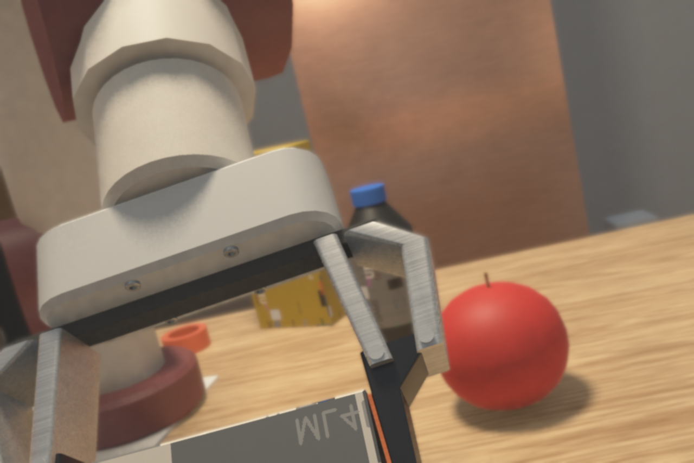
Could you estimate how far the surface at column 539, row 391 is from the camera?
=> About 420 mm.
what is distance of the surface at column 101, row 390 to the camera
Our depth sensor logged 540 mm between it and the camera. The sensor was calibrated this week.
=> It's 540 mm away.
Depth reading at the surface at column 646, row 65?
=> Depth: 3196 mm.
